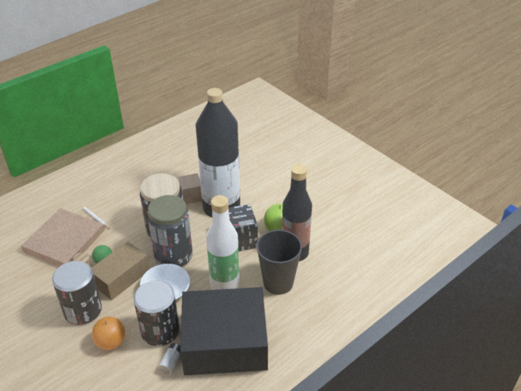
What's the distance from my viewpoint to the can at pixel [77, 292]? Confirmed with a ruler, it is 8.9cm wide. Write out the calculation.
Real size ~ 8.9 cm (your figure)
Edges: (58, 299), (96, 286)
Apparent size = sqrt((96 - 58)**2 + (299 - 286)**2) = 40 px
Focal length ~ 640 px
Distance from the camera = focal length * real size / apparent size = 640 * 8.9 / 40 = 142.4 cm
